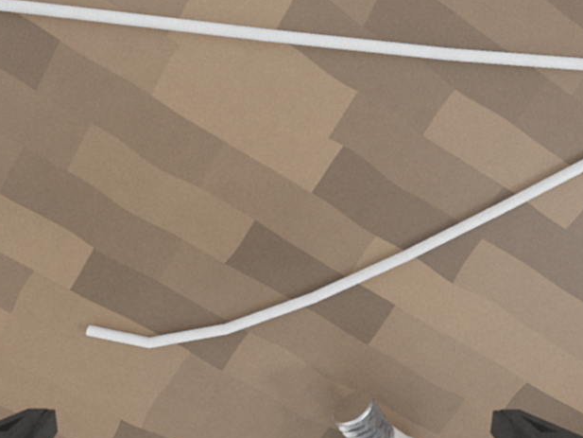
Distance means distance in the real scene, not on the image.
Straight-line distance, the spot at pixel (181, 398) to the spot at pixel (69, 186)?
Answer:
About 4 in.
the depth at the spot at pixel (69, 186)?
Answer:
About 6 in.
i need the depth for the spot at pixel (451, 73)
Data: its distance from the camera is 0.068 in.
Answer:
Roughly 6 in. The 0.068 in figure must have the wrong number or unit.
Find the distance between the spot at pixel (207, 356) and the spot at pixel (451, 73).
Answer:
About 5 in.
